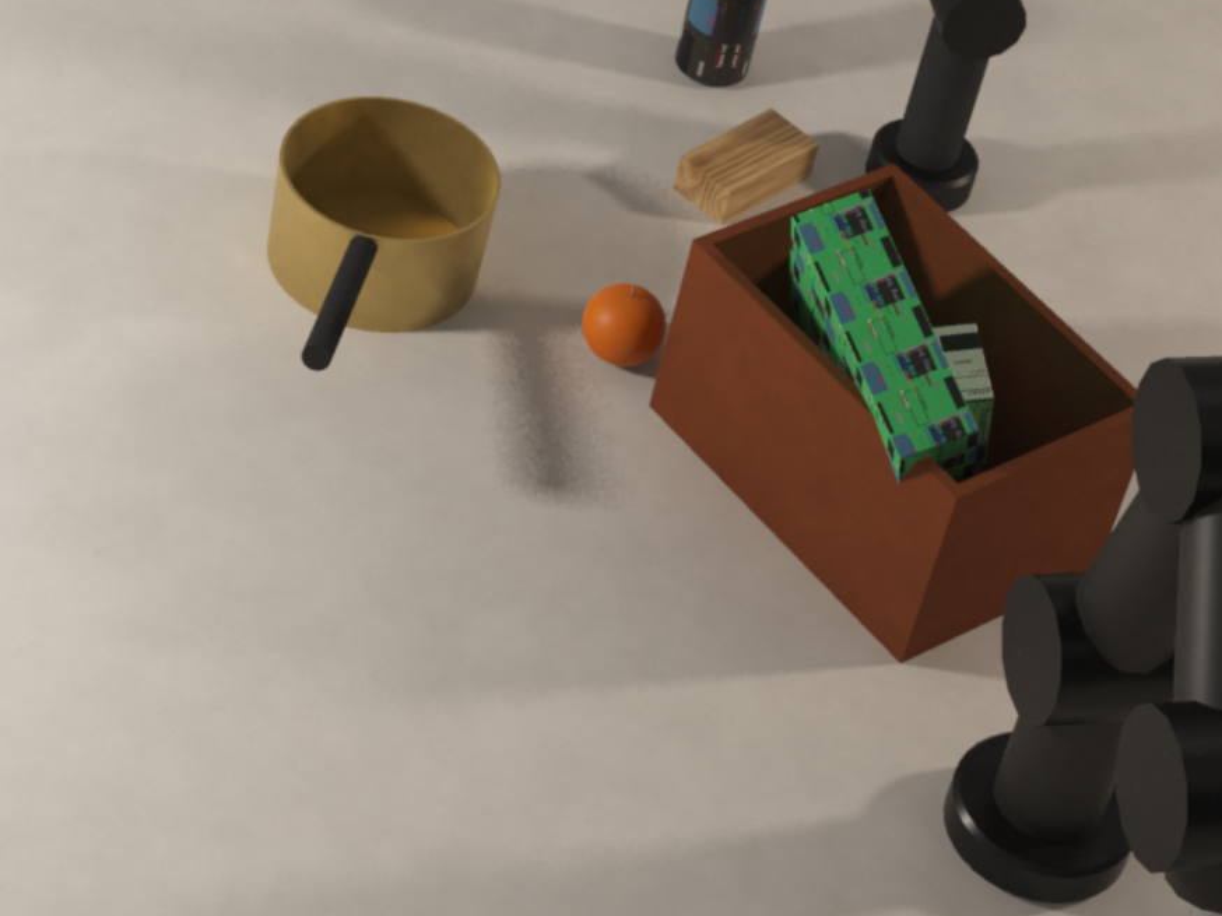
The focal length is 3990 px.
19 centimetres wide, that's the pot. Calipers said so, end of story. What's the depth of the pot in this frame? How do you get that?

Real span = 19.0 cm (from the question)
Edge pixels: (267, 256), (499, 175)
Span in pixels = √((499 - 267)² + (256 - 175)²) = 246 px
Distance = focal length × real span / span in pixels = 3990 × 19.0 / 246 = 308.2 cm
